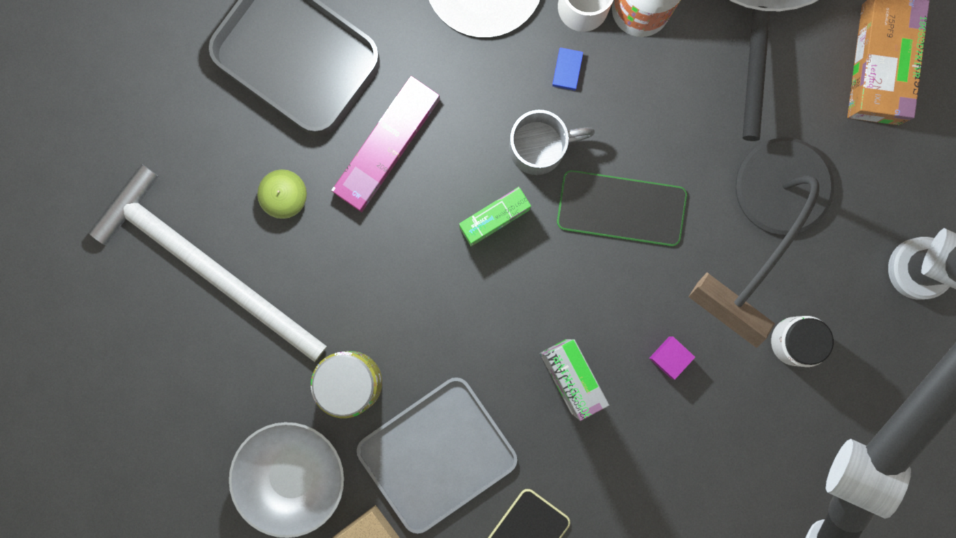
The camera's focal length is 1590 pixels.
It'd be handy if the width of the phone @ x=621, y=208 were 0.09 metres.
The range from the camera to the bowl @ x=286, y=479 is 2.01 metres.
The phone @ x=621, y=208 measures 0.08 metres across.
